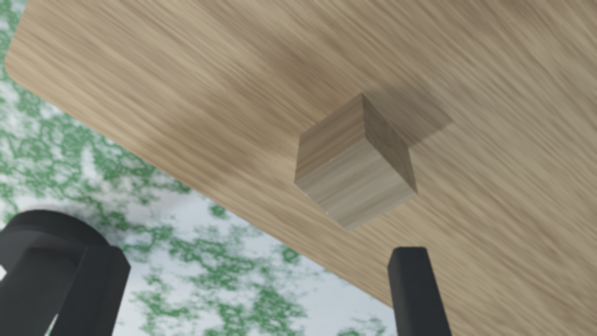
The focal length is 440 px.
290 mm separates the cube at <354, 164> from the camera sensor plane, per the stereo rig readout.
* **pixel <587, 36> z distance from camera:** 289 mm
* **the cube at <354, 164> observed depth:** 290 mm
